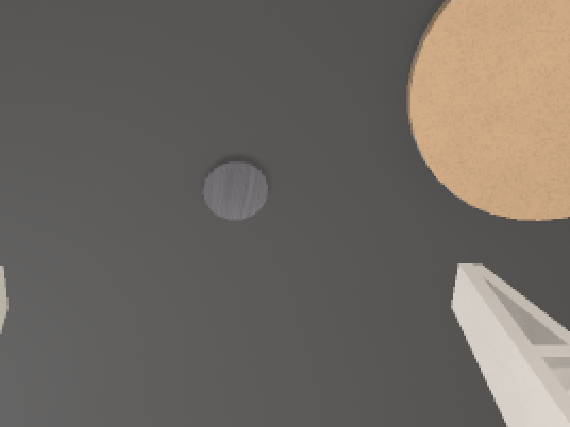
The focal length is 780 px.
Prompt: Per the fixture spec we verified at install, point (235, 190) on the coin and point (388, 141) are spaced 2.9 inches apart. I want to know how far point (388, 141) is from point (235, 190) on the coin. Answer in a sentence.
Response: It comes to 2.9 inches.

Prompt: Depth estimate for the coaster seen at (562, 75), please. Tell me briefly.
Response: 14 inches from the camera.

